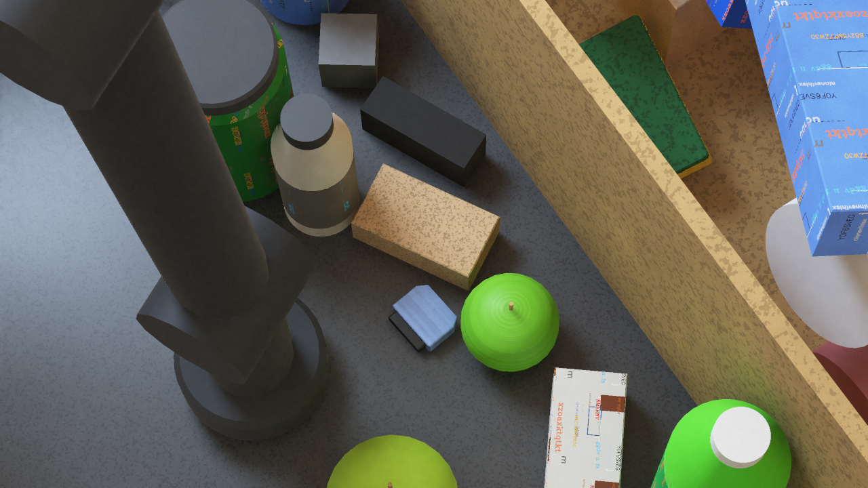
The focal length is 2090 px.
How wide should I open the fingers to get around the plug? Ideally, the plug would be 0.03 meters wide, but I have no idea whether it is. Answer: 0.04 meters
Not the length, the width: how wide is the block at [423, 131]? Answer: 0.04 meters
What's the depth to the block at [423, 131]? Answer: 1.31 meters
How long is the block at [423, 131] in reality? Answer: 0.08 meters
